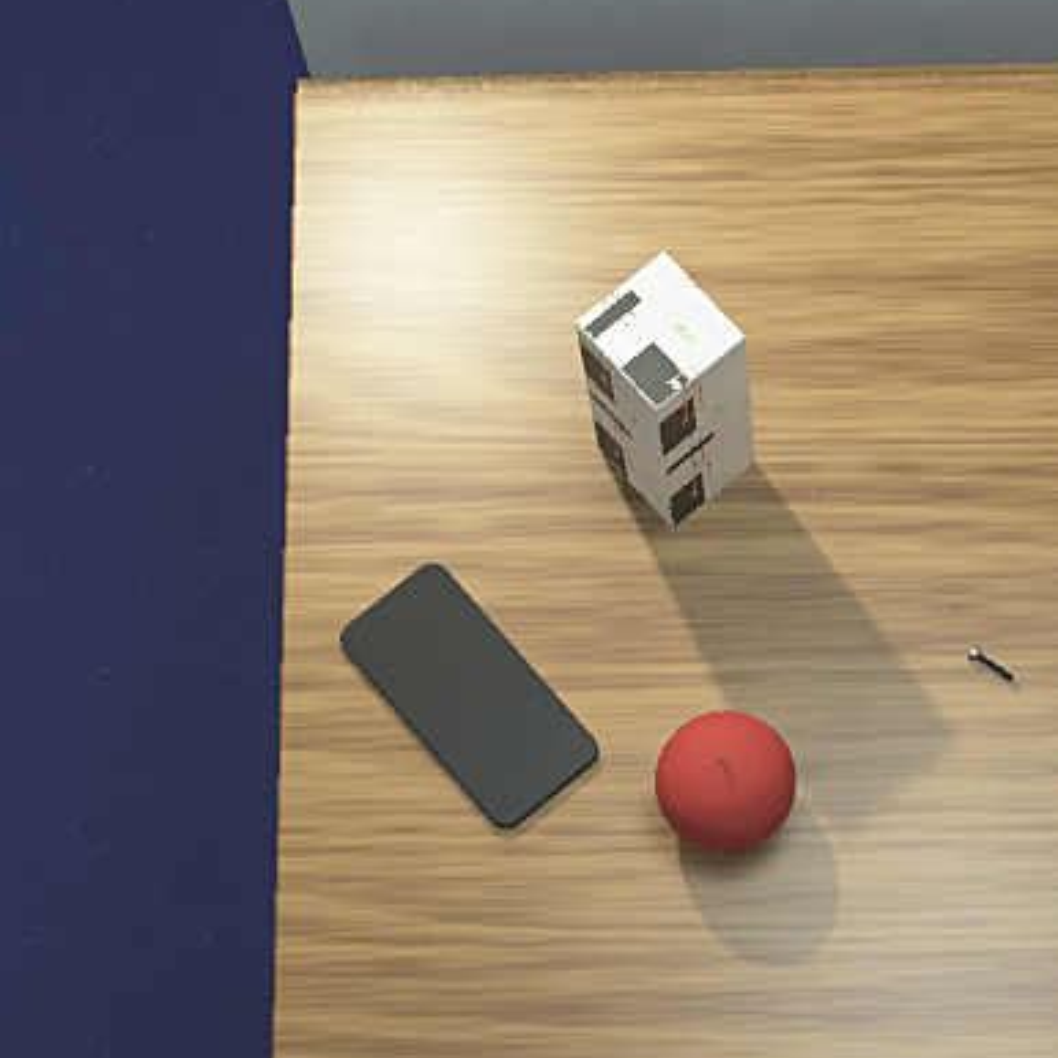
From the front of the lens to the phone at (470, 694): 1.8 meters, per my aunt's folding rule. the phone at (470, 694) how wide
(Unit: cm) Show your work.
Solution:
Depth ≈ 180.0 cm, as given
Endpoints: (421, 736), (519, 652)
Size in the image = √((519 - 421)² + (736 - 652)²) = 129 px
Focal length ≈ 4030 px
Real size = depth · size in the image / focal length = 180.0 · 129 / 4030 = 5.8 cm
